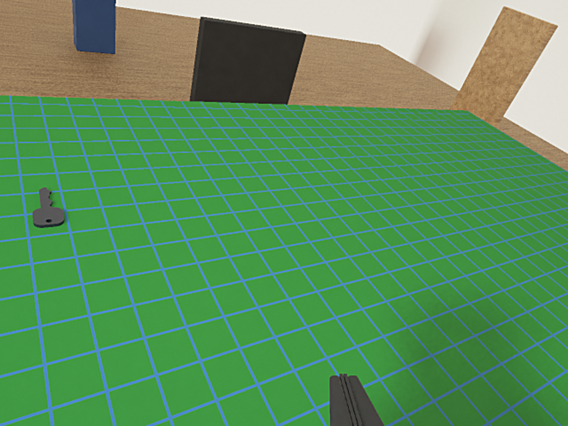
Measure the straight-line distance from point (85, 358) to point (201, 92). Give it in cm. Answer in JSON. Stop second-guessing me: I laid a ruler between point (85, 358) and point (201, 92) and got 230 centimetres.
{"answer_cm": 230}
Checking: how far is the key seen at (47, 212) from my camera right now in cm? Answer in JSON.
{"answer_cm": 31.2}
